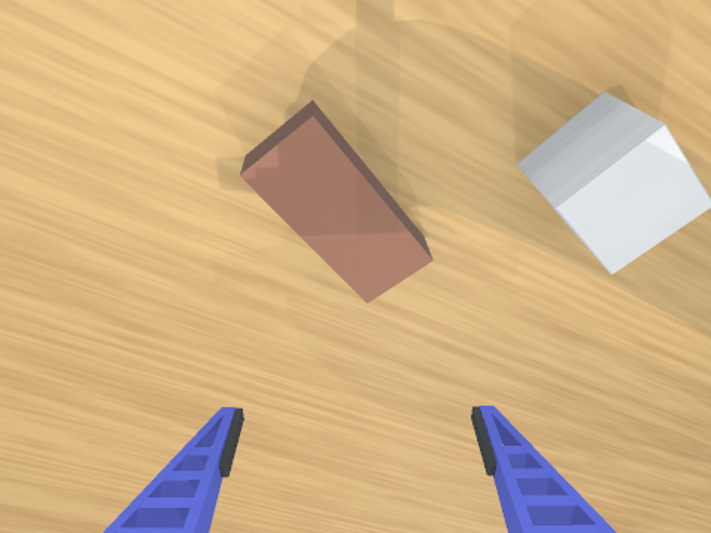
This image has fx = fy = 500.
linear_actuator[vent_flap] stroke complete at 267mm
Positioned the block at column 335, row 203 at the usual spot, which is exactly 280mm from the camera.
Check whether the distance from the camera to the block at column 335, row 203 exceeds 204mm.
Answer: Yes.
